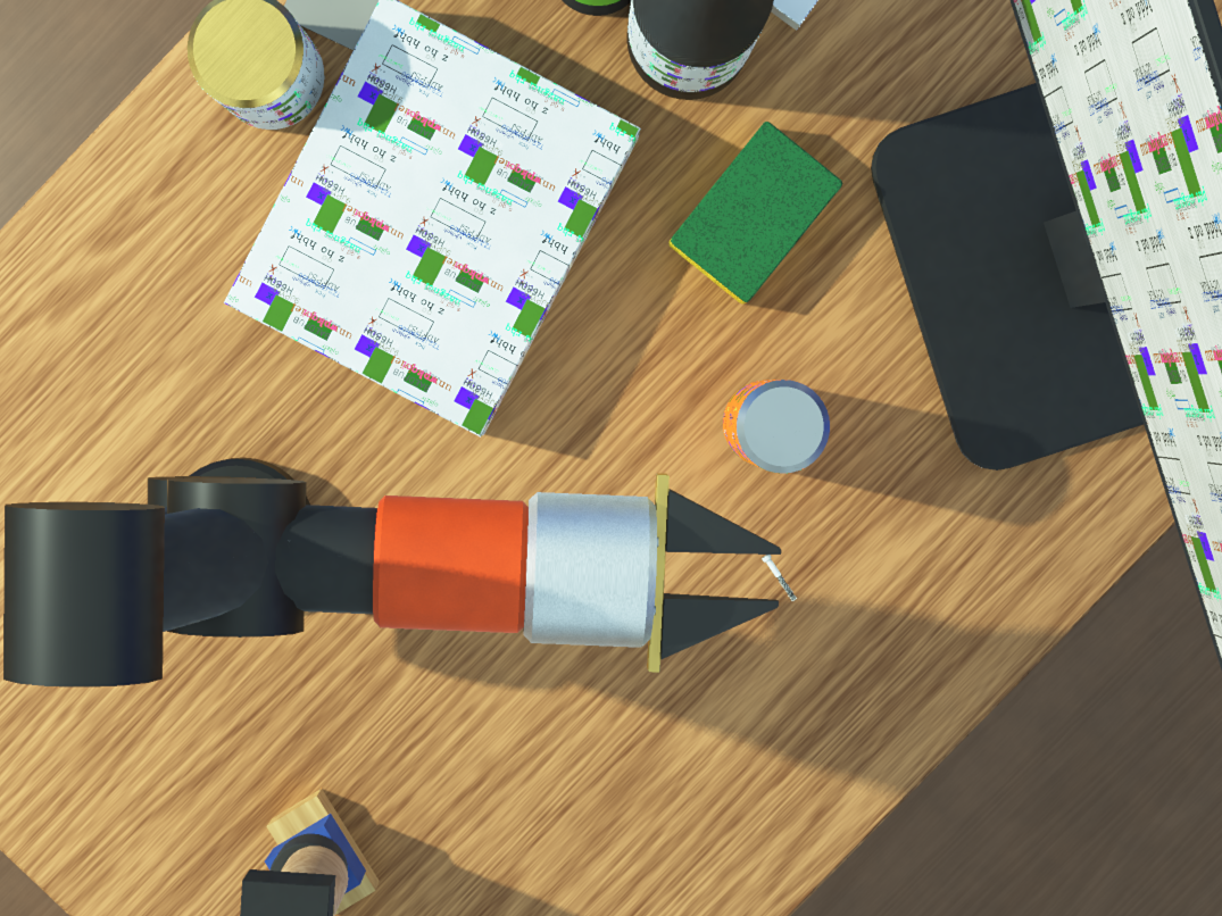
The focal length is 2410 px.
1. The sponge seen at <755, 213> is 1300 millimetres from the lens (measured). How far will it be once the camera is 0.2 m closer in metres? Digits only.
1.1
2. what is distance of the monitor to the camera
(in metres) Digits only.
1.13
